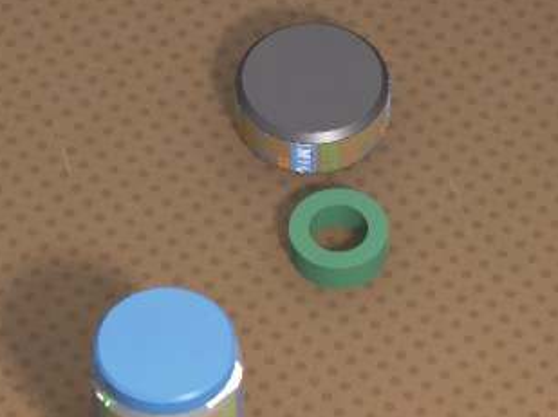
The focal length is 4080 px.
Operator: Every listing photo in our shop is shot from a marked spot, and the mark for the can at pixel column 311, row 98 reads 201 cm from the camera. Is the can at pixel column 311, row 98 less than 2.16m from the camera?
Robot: Yes.
